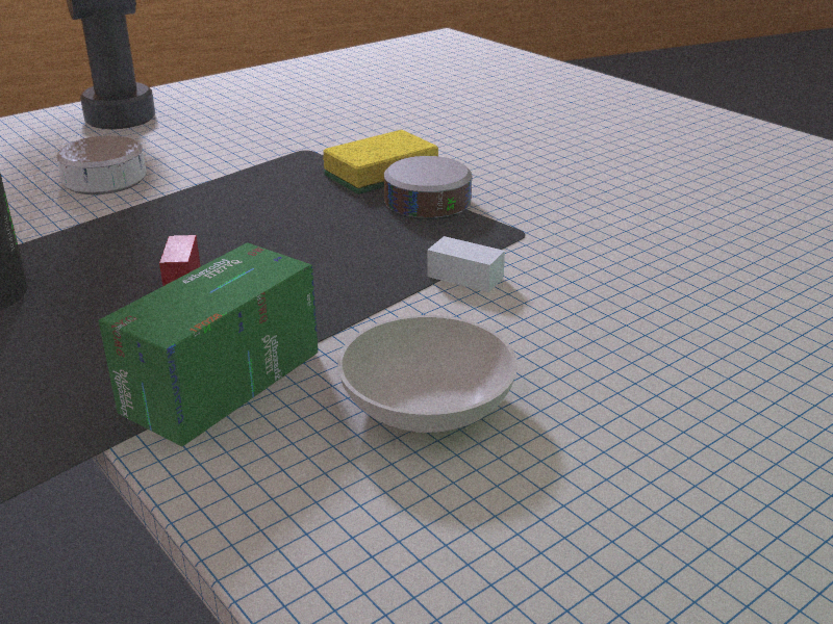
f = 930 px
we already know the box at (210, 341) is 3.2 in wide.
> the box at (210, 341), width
3.2 in
